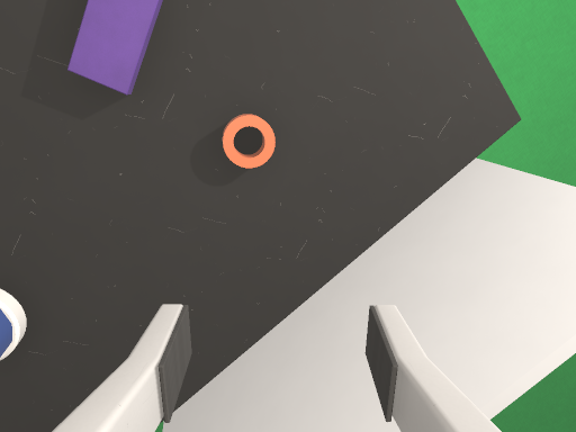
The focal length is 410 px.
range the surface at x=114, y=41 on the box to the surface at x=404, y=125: 12 in
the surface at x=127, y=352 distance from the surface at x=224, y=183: 9.3 in
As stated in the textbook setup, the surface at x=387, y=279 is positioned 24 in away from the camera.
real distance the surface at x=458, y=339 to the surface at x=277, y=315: 8.2 in
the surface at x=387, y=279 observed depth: 24 in
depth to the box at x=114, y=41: 13.9 in
